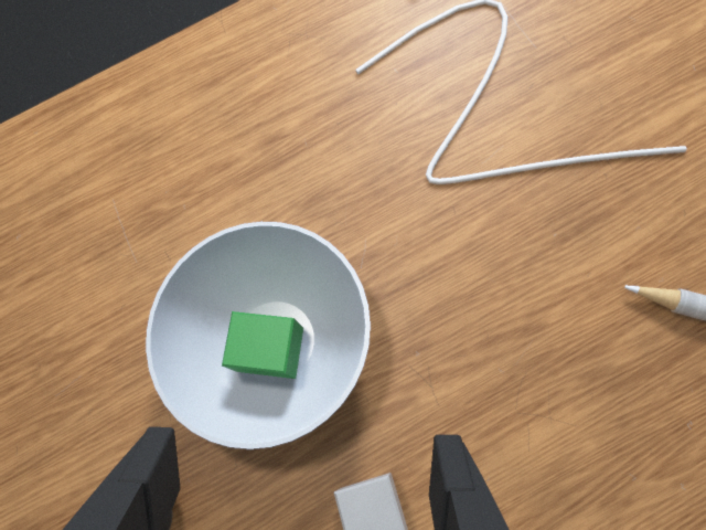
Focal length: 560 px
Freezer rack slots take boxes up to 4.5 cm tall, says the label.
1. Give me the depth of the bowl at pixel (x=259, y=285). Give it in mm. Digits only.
425
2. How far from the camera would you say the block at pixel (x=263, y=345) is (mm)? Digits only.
376
